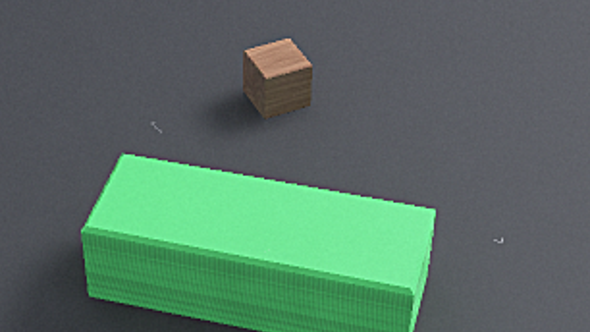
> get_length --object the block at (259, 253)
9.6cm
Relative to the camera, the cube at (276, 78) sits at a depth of 45.3cm.
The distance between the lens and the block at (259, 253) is 37.5cm.
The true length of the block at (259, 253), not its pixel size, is 9.6cm.
